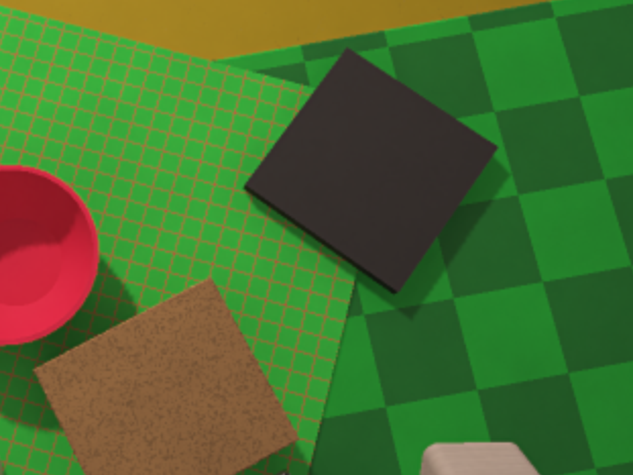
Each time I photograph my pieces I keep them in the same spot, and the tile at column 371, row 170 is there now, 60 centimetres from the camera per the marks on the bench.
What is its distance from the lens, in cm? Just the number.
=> 60
